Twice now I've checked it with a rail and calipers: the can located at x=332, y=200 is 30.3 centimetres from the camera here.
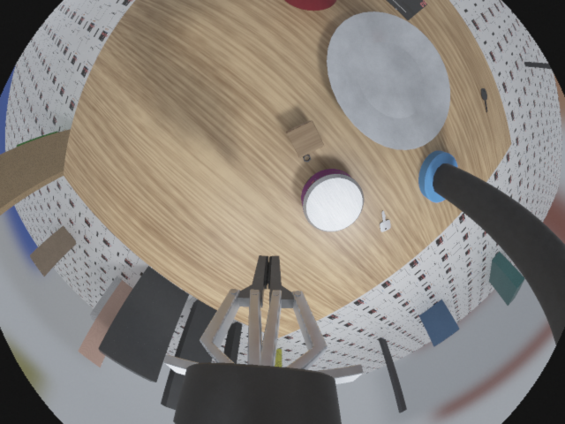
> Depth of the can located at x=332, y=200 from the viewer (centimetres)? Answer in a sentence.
The camera sees the can located at x=332, y=200 at a depth of 30.3 centimetres.
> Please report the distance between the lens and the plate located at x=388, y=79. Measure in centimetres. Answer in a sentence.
Along the camera's viewing axis, the plate located at x=388, y=79 is 23.9 centimetres out.
